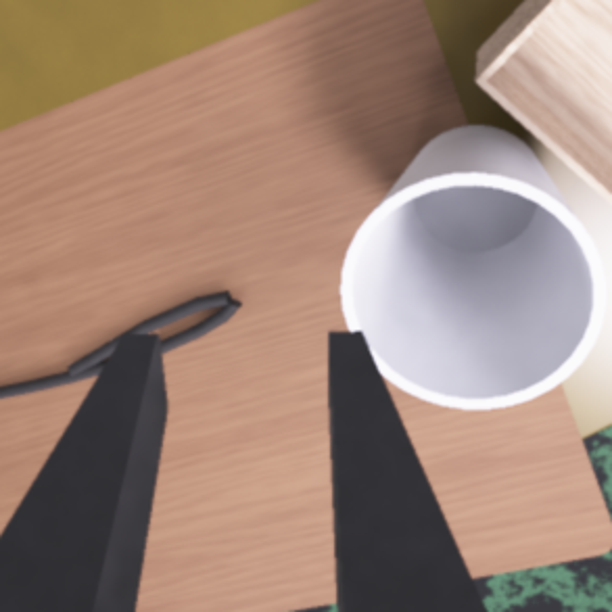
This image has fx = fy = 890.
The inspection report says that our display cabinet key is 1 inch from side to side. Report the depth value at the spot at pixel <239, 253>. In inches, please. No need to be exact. 14 inches
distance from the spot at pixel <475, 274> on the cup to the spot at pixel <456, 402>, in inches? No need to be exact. 3 inches
